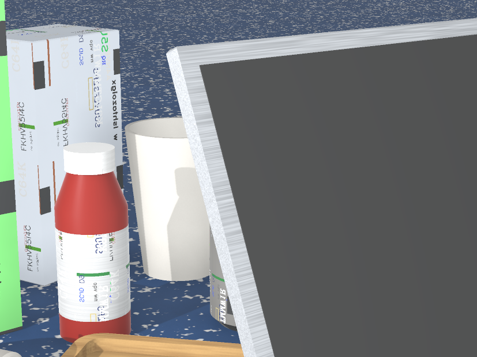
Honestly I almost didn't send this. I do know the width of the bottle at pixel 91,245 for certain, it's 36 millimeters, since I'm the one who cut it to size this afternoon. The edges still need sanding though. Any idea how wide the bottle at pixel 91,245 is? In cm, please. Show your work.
Real size = 3.6 cm, as given
There's nothing to calculate: the width is 3.6 cm.
